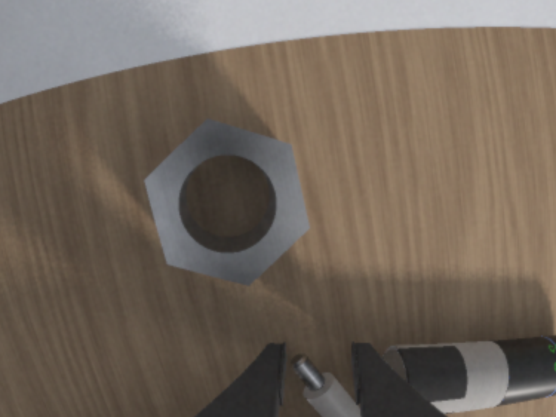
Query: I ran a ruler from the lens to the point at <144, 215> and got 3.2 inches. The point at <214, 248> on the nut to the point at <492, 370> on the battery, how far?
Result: Straight line: 2.5 inches.
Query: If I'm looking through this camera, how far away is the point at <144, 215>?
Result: That's given as 3.2 inches.
